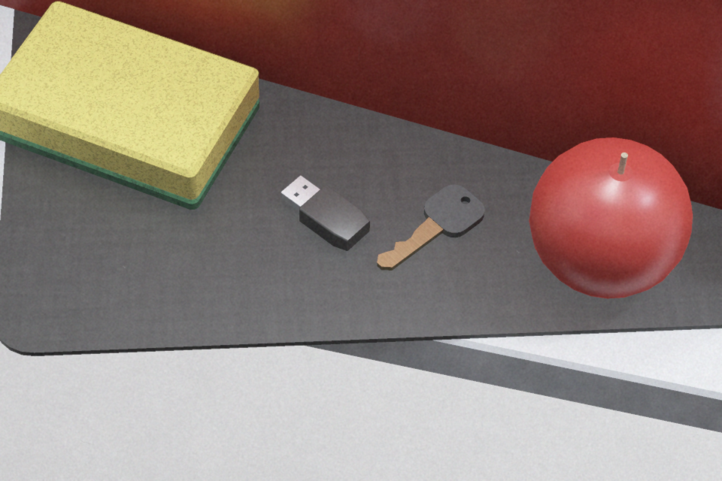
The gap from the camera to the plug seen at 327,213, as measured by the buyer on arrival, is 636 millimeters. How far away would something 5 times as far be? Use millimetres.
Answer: 3180 millimeters
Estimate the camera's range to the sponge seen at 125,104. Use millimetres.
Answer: 646 millimeters
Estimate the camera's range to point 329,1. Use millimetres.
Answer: 636 millimeters
